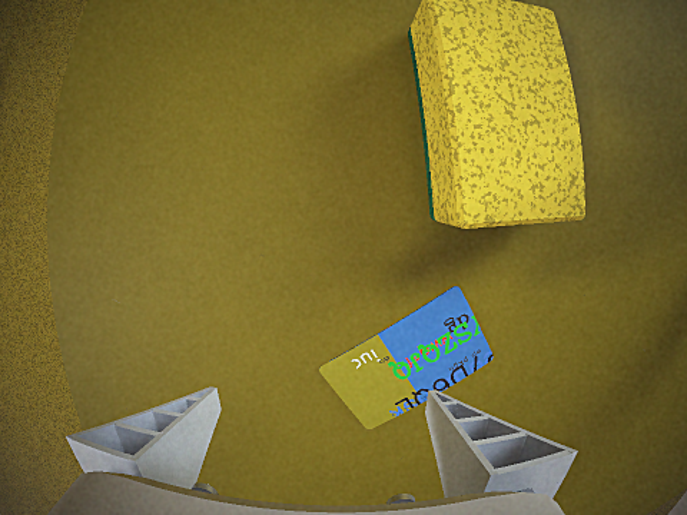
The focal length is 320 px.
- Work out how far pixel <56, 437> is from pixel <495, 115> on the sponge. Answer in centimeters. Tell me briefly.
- About 207.4 centimeters, straight-line.
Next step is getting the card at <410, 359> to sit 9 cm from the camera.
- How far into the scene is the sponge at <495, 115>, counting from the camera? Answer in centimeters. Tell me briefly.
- Roughly 10.4 centimeters.
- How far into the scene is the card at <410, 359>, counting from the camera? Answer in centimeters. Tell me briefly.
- It's about 16.5 centimeters away.
